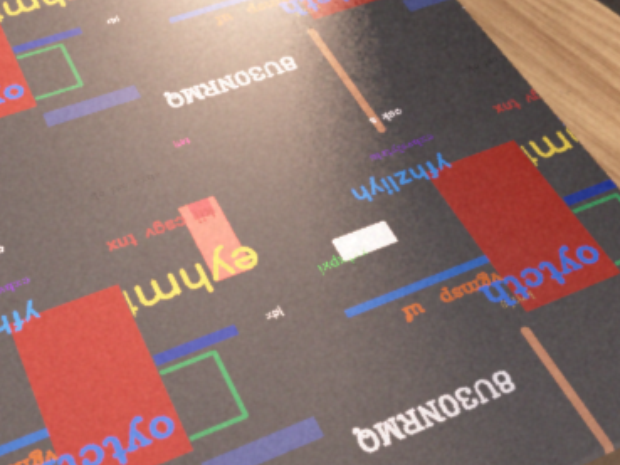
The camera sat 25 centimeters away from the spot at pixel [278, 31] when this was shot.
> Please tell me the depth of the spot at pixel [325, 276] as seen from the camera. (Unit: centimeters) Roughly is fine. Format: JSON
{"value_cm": 21}
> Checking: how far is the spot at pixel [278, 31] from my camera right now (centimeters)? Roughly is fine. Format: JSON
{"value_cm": 25}
